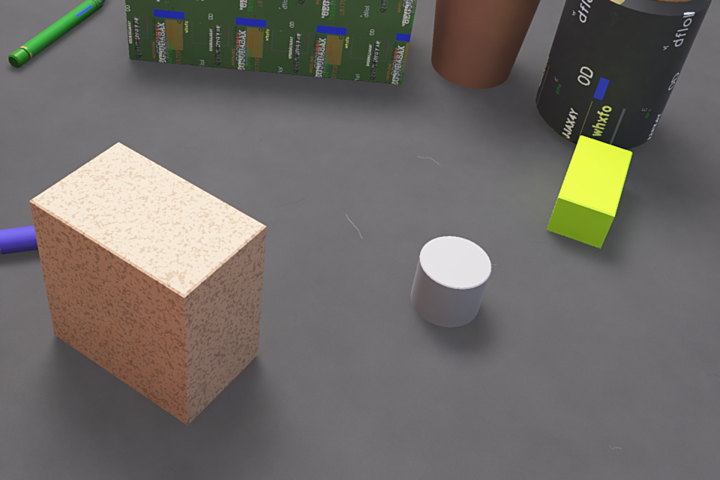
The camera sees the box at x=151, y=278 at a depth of 34.5 cm.
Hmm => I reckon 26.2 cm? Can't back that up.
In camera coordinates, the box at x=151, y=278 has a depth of 34.5 cm.
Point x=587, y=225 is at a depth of 50.6 cm.
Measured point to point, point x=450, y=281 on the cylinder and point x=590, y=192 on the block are 11.8 cm apart.
